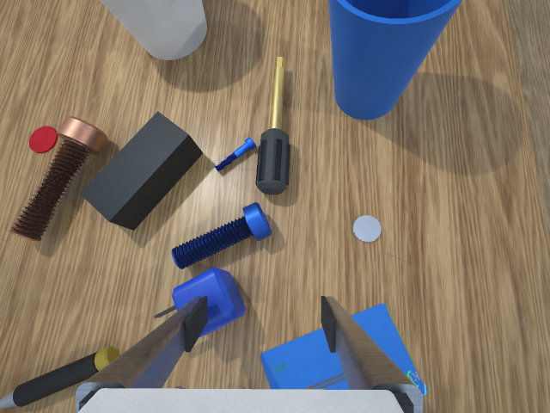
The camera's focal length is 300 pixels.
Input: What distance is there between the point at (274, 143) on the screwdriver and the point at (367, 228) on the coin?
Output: around 3.4 in
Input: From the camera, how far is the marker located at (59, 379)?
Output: around 7.4 in
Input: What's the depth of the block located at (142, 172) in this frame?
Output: around 8.1 in
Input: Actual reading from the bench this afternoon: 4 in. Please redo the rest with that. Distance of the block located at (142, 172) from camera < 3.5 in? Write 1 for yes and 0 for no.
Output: 0
